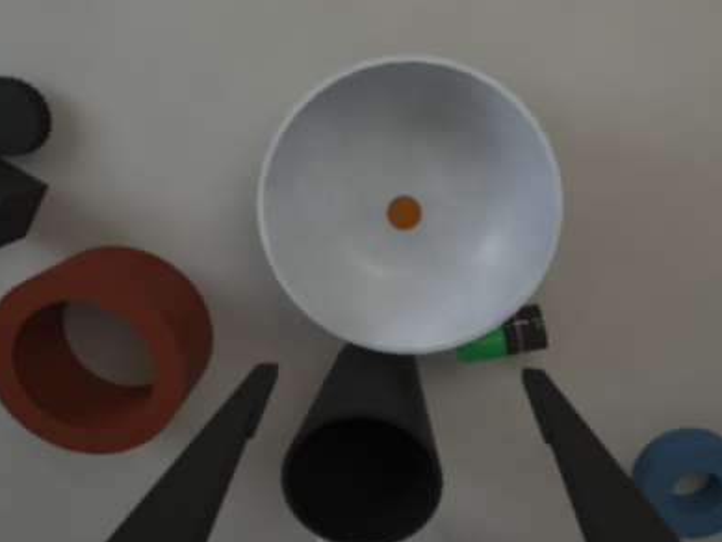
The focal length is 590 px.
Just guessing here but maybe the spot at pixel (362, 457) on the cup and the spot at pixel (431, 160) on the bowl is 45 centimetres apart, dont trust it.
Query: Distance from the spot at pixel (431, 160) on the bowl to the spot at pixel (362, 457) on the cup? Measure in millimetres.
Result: 167
